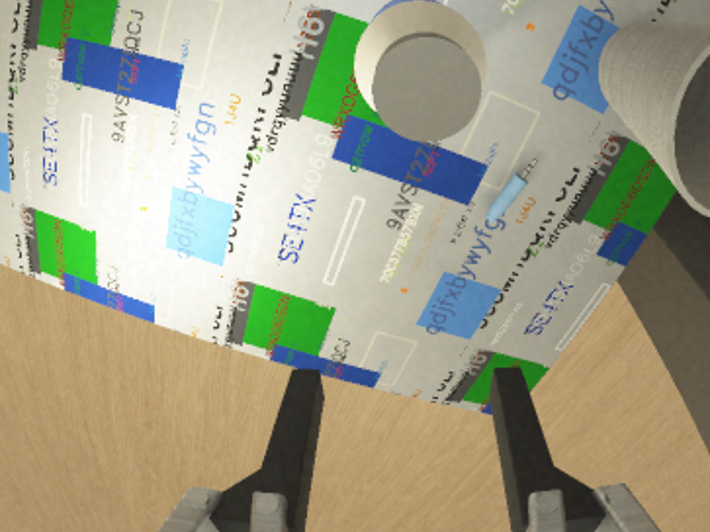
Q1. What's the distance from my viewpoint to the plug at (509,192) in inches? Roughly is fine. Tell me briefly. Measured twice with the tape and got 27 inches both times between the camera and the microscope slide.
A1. Roughly 10 inches from the viewpoint.

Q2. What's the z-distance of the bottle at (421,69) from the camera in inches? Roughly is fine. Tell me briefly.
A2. Depth: 5 inches.

